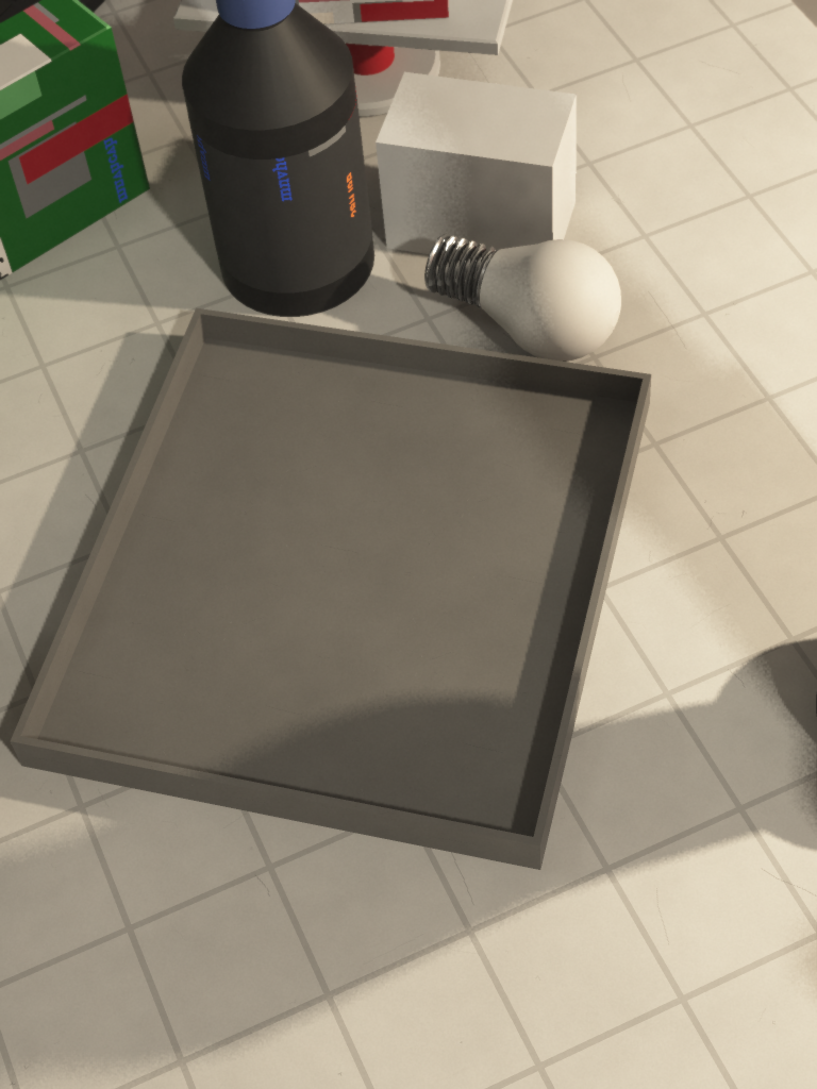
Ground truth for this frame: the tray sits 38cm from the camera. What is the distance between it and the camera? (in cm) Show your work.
Distance = 38.0 cm (given)
No estimate is needed, so the answer is 38.0 cm.
